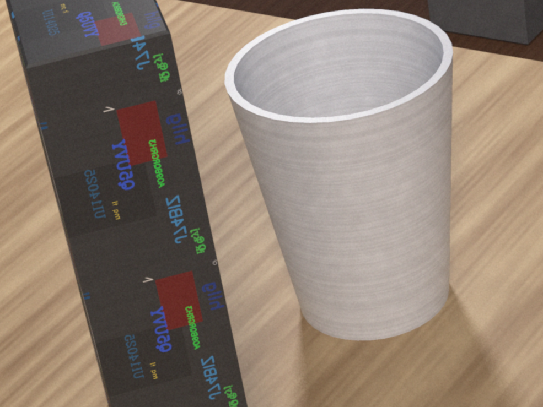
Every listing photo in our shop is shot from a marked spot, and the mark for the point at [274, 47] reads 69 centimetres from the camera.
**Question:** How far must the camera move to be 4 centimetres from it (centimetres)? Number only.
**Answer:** 65

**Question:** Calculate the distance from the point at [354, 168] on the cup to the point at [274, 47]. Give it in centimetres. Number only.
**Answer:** 6.8

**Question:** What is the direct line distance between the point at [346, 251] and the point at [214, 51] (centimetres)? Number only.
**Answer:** 24.4

